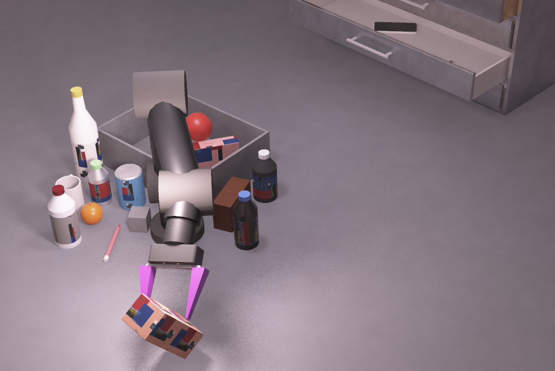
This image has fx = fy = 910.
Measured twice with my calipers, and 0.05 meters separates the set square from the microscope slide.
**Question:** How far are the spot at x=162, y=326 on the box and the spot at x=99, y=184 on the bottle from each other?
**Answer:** 0.7 meters

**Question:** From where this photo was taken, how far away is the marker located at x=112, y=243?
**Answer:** 2.35 meters

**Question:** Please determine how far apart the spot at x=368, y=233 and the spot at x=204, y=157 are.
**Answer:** 0.53 meters

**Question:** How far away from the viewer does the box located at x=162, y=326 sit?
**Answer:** 1.86 meters

